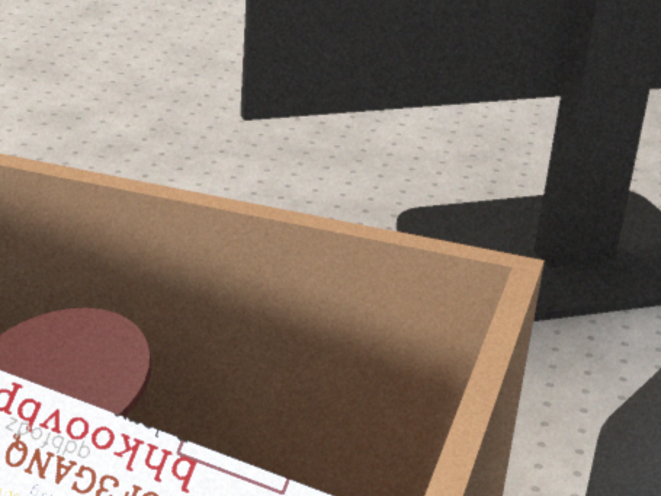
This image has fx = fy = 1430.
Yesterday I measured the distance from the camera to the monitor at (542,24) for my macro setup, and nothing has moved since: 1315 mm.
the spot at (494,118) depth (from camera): 1767 mm
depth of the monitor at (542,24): 1315 mm
